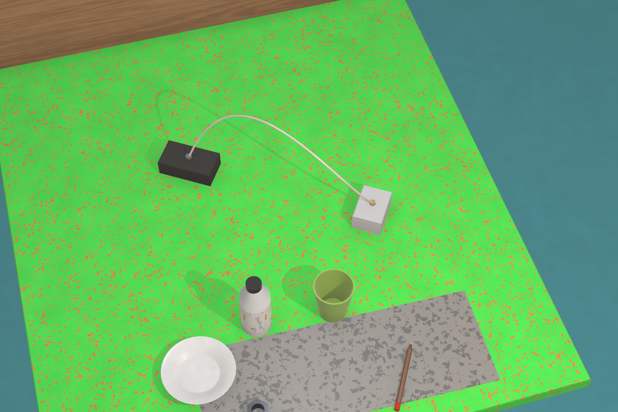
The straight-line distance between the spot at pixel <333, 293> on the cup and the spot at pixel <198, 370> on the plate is 1 foot.
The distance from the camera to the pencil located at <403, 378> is 6.5 feet.
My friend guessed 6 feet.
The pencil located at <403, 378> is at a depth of 6.5 feet.
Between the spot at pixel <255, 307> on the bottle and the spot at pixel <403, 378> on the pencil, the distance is 1 foot.
